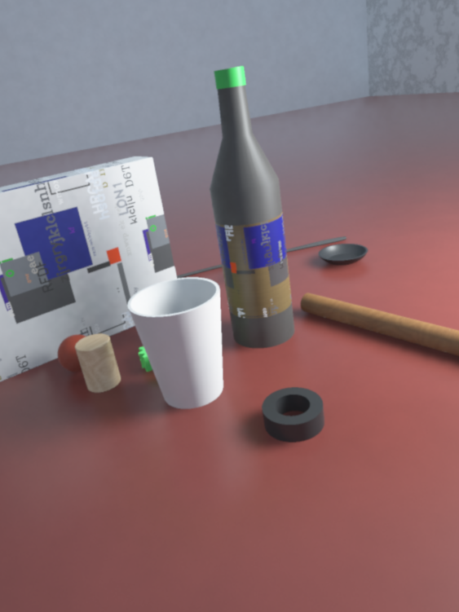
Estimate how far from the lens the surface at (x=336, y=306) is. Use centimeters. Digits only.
60
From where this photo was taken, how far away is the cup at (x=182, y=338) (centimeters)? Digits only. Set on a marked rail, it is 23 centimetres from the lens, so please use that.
23
